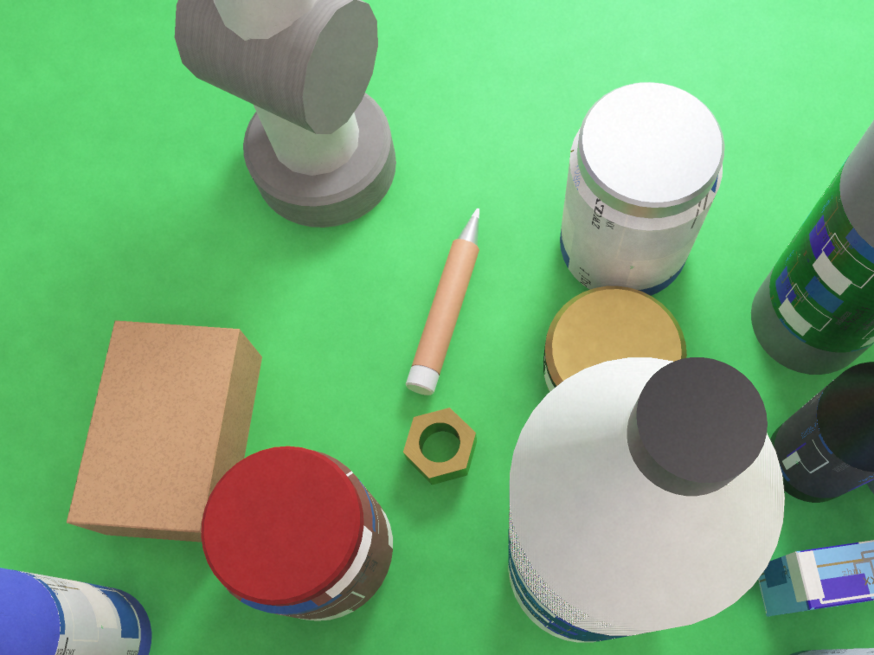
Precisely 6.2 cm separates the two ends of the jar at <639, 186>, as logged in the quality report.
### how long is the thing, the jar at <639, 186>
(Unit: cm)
6.2

